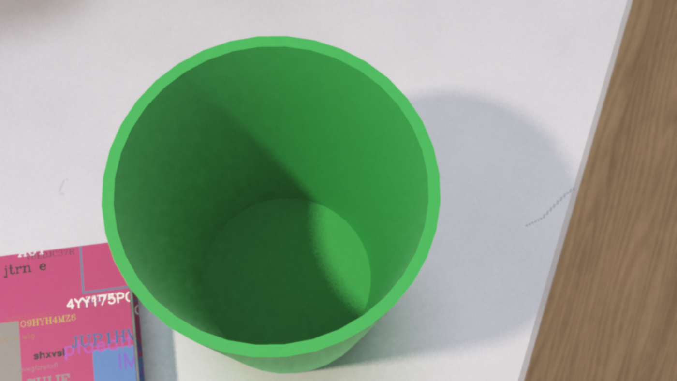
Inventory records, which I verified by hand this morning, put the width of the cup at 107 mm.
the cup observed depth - 515 mm
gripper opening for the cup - 107 mm
